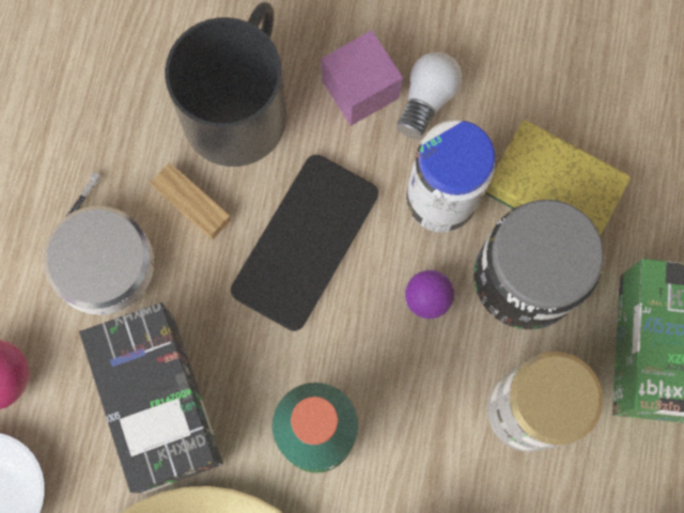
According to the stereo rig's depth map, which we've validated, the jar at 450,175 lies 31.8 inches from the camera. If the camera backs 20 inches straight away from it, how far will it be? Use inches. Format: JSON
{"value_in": 51.8}

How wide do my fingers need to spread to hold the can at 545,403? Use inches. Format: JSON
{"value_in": 2.5}

